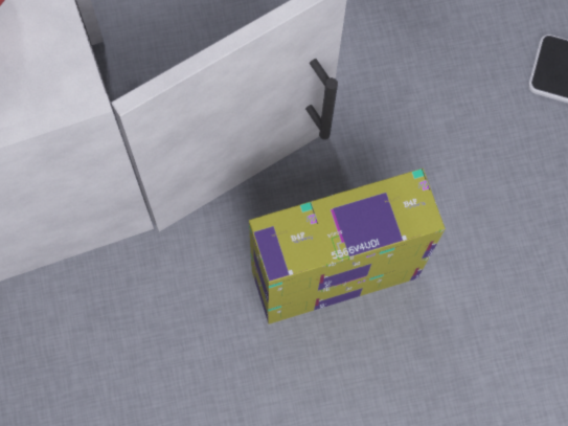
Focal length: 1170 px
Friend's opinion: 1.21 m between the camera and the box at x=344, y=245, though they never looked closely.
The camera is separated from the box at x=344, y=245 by 1.024 m.
